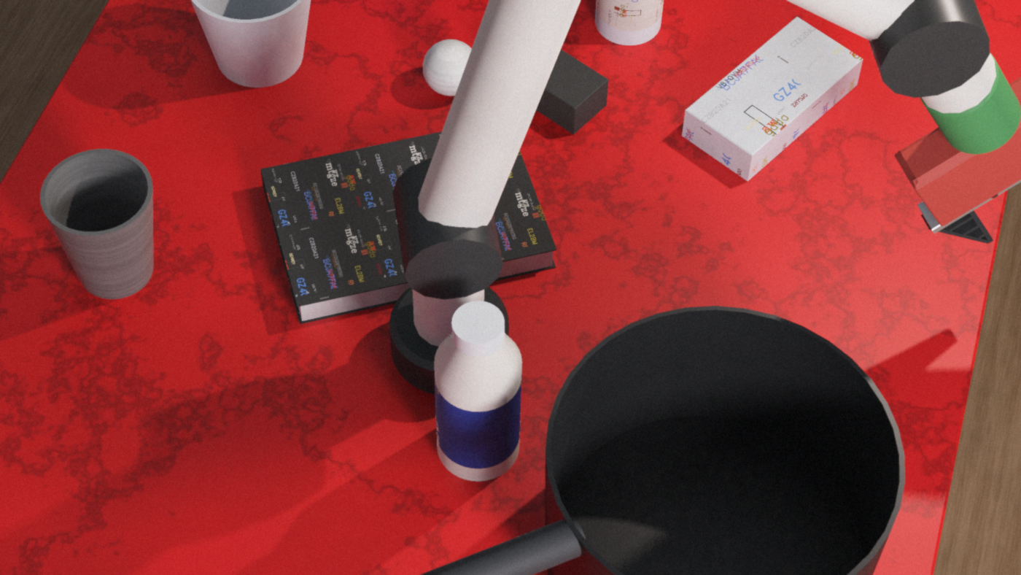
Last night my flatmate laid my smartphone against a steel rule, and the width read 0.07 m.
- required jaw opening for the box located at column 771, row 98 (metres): 0.07
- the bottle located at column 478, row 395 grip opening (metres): 0.05
